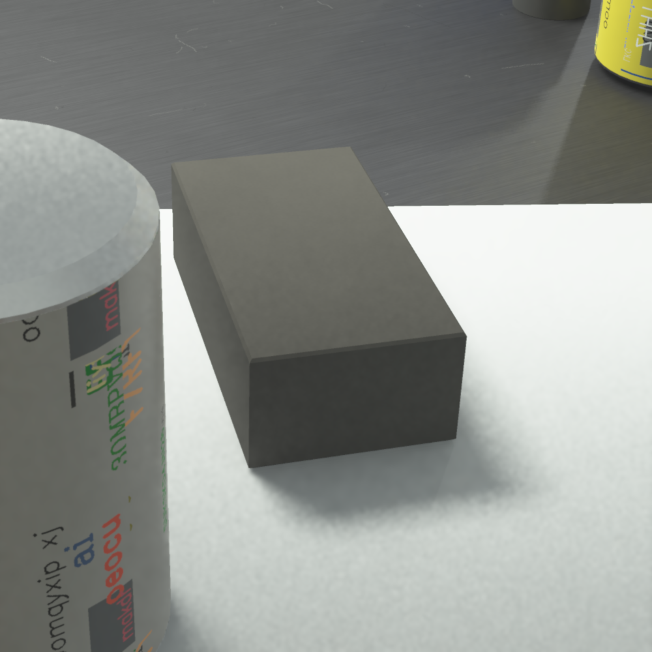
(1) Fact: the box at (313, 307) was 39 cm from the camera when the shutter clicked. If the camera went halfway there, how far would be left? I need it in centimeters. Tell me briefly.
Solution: That would be 19.5 cm.
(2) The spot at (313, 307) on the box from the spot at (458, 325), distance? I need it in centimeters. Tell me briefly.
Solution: Straight line: 3.8 cm.
